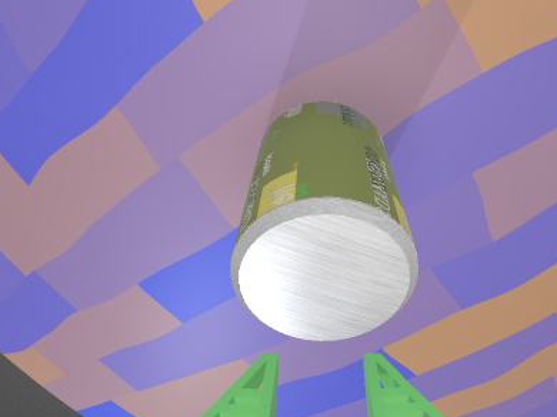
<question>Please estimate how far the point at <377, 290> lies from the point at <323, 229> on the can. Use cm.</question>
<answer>3.7</answer>
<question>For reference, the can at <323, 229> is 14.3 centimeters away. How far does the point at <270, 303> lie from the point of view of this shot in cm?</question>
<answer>16.3</answer>
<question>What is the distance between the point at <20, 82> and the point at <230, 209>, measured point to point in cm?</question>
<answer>14.8</answer>
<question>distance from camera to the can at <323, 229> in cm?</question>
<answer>14.3</answer>
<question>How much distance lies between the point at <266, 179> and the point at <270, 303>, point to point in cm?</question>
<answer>4.6</answer>
